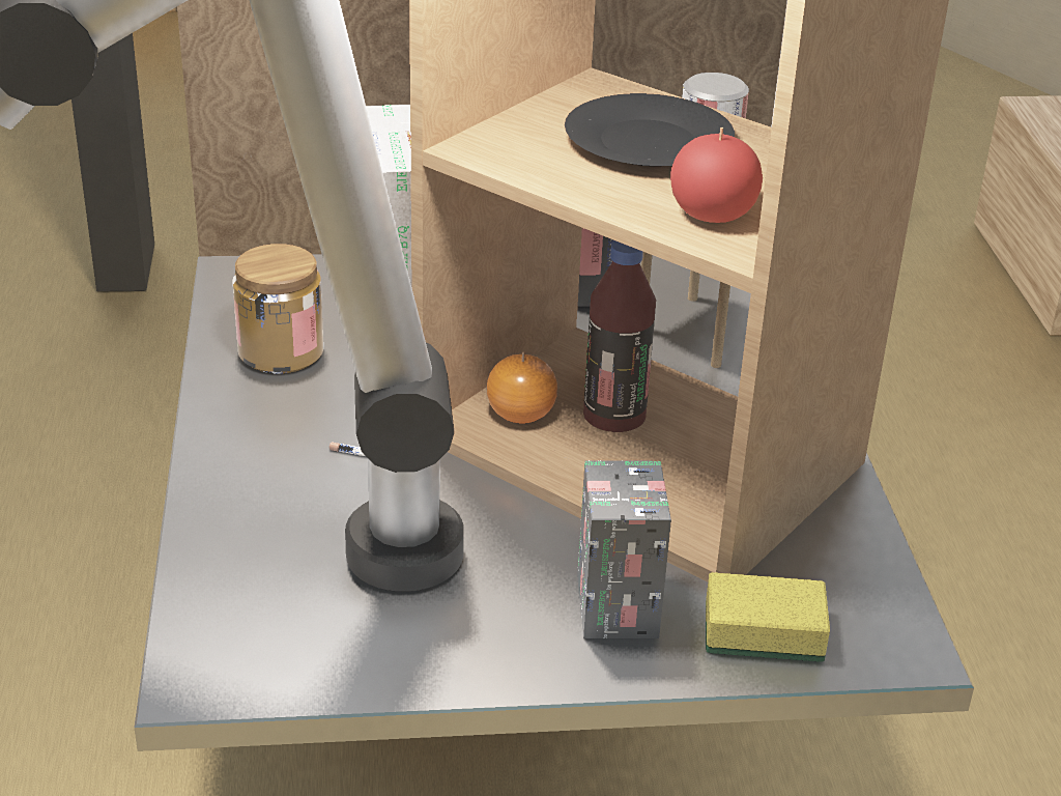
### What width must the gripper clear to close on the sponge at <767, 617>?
About 0.07 m.

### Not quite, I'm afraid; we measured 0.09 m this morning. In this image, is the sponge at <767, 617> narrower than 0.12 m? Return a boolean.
True

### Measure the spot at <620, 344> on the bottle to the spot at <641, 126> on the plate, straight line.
About 0.27 m.

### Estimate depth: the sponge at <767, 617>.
About 1.78 m.

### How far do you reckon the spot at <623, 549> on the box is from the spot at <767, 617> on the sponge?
About 0.18 m.

